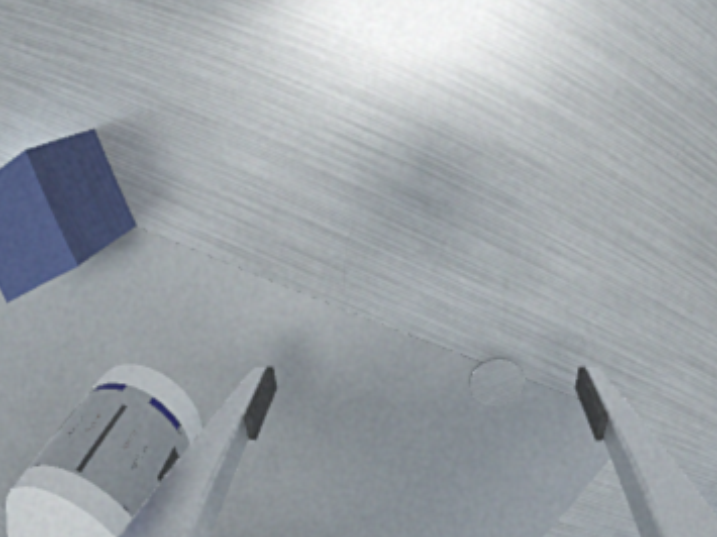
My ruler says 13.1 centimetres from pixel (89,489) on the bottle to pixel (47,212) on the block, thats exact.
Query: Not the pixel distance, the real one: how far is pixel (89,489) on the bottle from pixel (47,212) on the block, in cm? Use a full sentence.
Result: In the real scene, pixel (89,489) on the bottle and pixel (47,212) on the block are separated by 13.1 centimetres, point to point.
